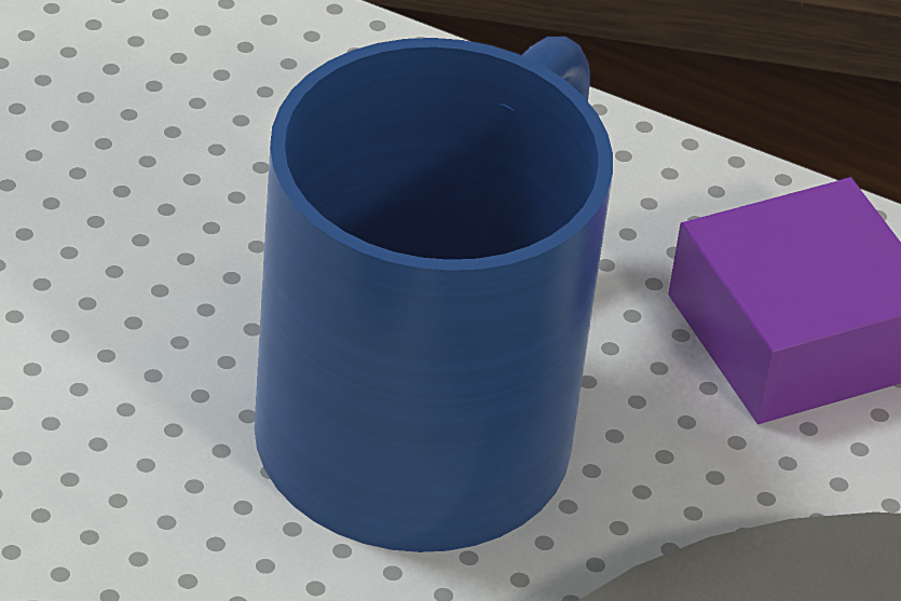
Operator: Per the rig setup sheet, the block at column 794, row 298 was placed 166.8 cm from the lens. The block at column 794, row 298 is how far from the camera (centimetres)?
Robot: 166.8 cm.
